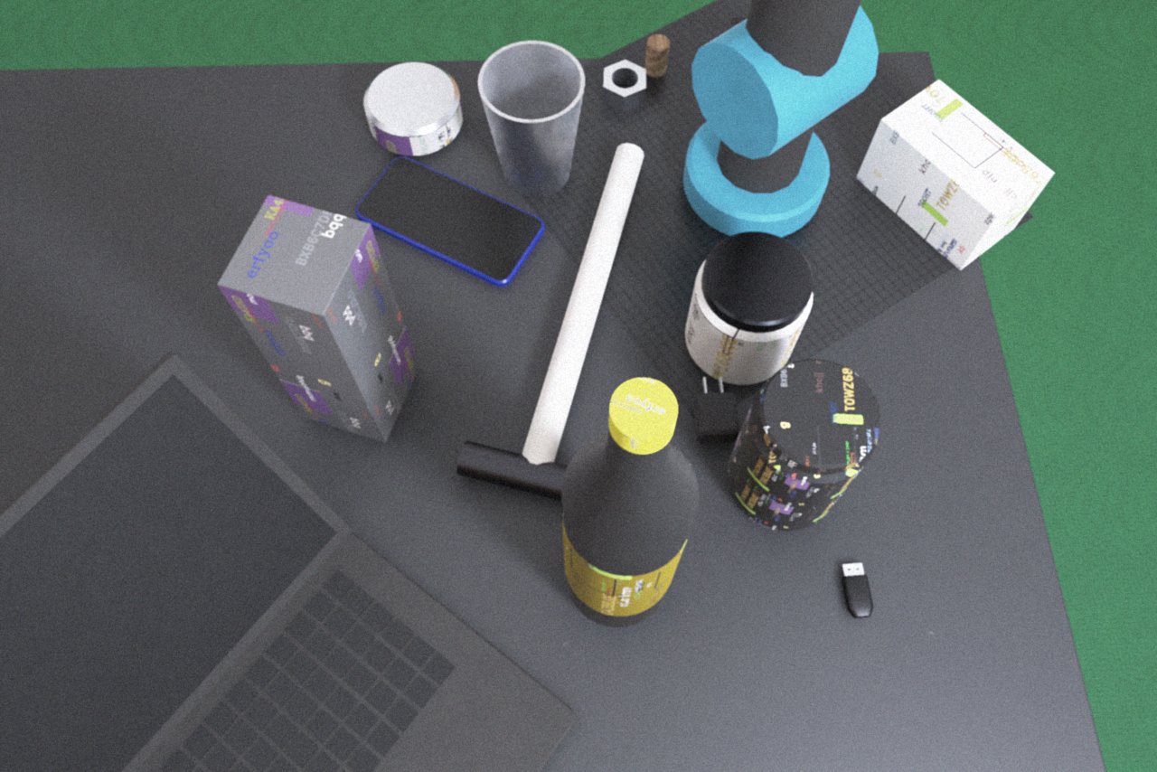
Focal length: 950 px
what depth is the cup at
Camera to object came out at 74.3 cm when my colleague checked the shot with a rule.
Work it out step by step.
Distance from the camera ≈ 74.3 cm (as stated)
There's nothing to calculate: the depth is 74.3 cm.
